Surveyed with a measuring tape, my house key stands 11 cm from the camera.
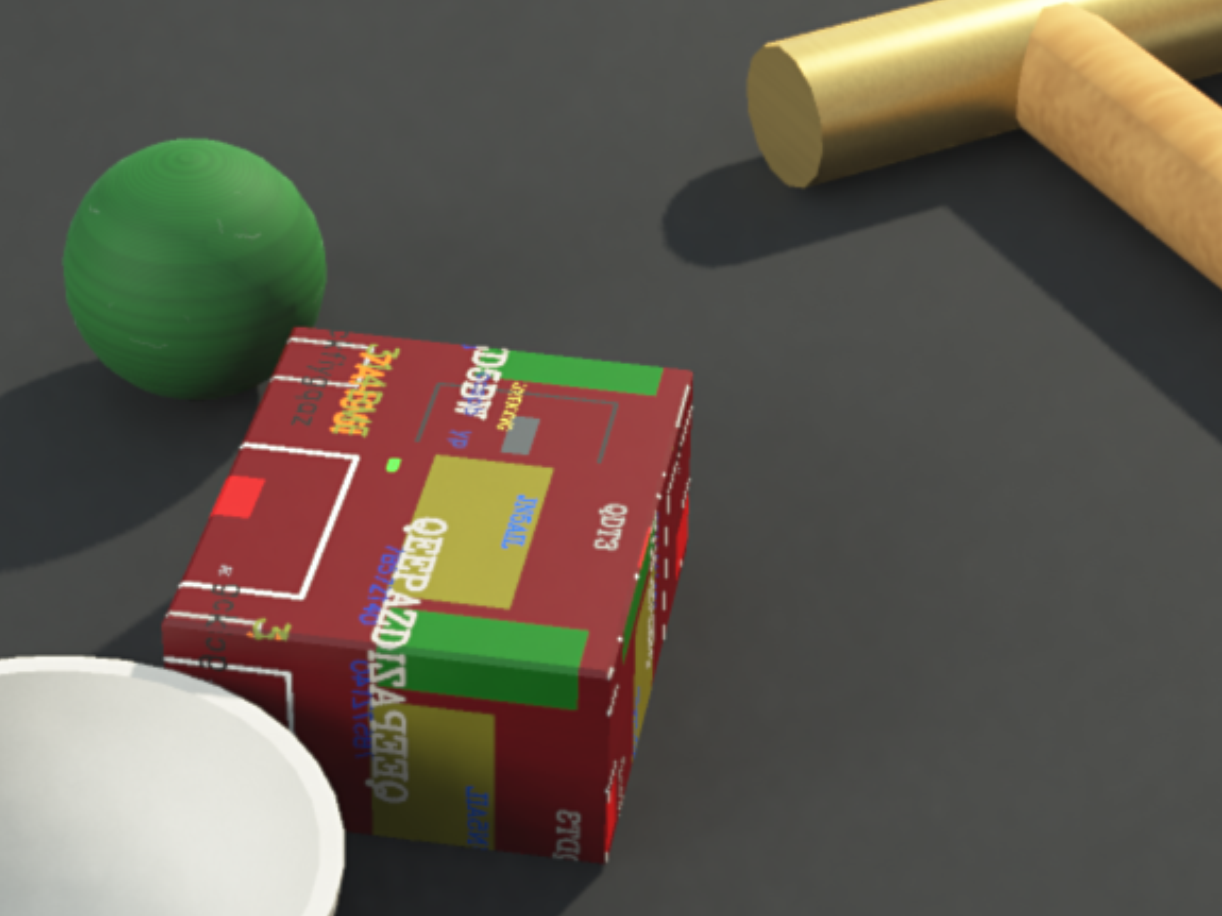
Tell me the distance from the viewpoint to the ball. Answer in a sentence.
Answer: Seen from the camera, the ball lies at a depth of 54 cm.
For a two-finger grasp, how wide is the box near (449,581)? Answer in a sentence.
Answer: The width of the box near (449,581) is 7 cm.
